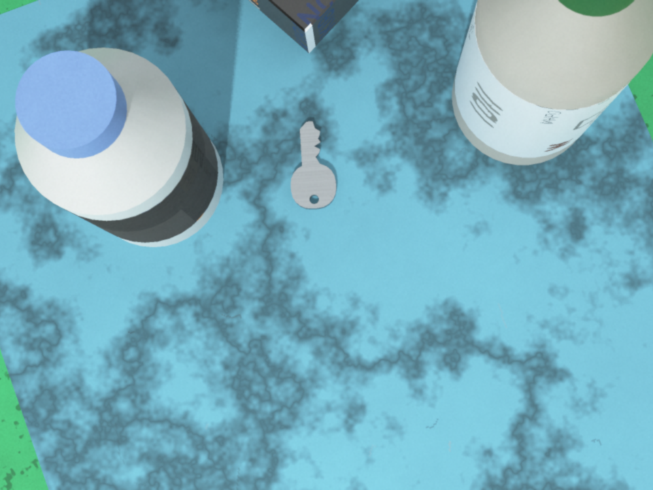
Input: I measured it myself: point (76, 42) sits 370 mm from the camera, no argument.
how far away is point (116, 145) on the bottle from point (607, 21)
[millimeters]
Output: 134 mm
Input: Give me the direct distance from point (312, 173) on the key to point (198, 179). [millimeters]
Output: 54 mm
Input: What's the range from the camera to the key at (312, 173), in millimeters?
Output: 357 mm
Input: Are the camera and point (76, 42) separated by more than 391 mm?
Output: no
